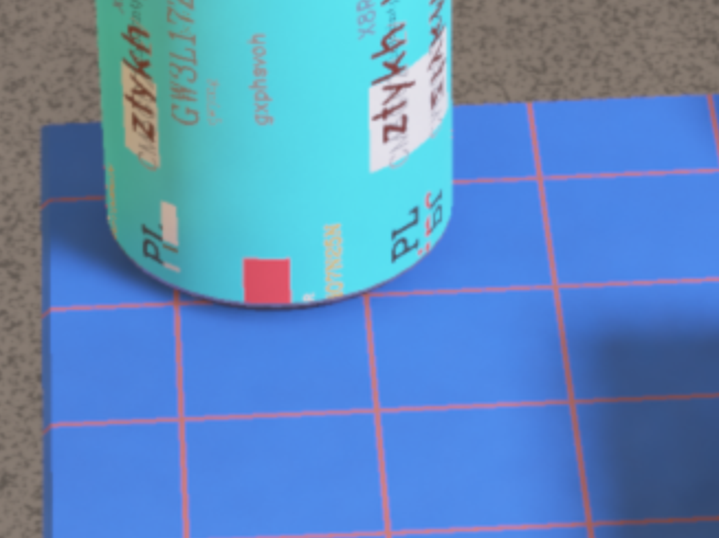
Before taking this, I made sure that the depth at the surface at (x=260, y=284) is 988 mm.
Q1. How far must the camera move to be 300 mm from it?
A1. 688 mm.

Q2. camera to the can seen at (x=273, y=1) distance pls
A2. 951 mm.

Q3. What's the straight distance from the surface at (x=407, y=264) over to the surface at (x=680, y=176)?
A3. 64 mm.

